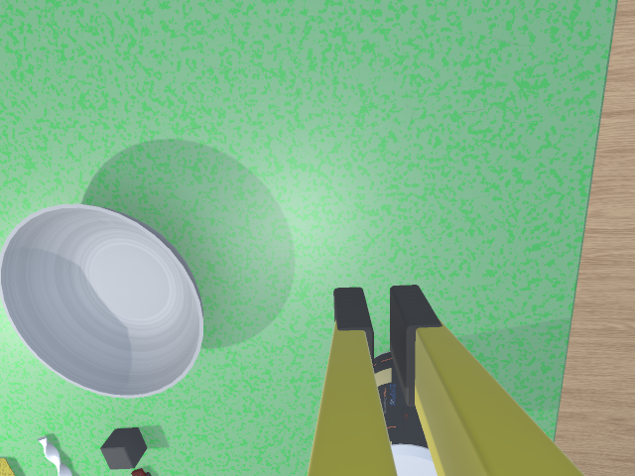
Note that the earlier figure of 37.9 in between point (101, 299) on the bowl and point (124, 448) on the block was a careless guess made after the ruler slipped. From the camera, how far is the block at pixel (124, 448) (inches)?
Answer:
17
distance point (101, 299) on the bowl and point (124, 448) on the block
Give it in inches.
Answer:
6
